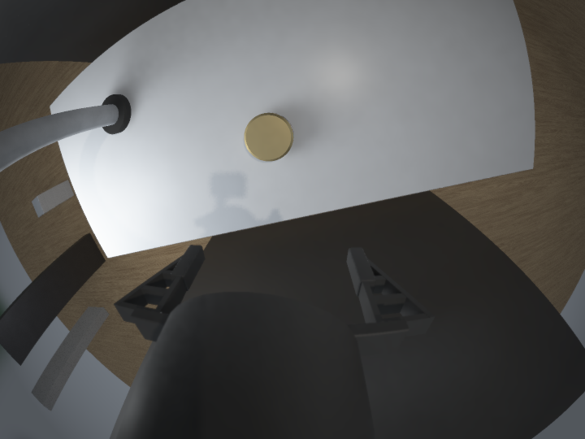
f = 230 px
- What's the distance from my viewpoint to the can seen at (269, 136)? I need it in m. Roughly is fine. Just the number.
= 0.37
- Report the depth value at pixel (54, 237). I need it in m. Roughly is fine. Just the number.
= 1.44
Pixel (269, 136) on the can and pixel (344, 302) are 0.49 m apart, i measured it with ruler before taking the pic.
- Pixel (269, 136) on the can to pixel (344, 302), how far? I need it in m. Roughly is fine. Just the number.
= 0.49
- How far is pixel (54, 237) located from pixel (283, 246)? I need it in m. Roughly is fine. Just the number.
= 2.23
